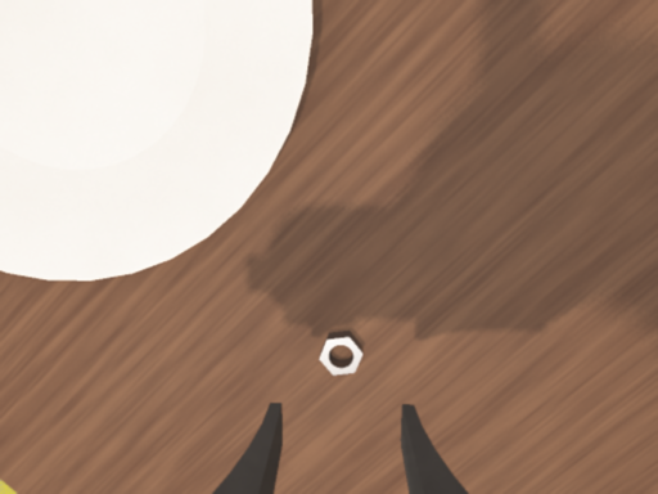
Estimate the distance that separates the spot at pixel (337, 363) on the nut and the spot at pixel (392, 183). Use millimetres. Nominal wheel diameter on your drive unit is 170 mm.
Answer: 80 millimetres
